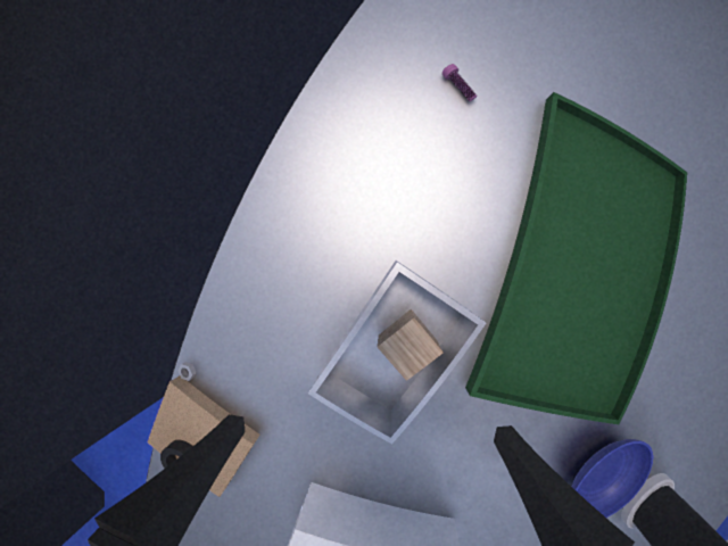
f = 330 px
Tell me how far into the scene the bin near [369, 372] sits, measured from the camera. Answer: It's 0.282 m away.
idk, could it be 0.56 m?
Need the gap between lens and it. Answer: Depth: 0.282 m.
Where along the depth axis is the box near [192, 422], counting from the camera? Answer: Maybe 0.281 m.
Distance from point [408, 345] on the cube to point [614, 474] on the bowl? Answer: Just about 0.333 m.
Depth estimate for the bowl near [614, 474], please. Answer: I'd estimate 0.27 m.
